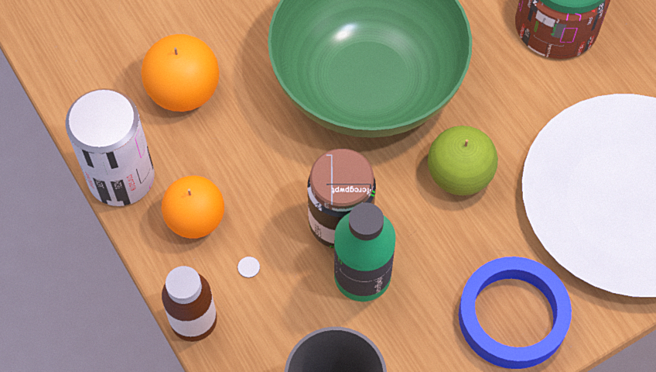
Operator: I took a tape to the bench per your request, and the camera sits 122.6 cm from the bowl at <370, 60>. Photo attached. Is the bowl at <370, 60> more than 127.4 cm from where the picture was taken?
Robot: No.
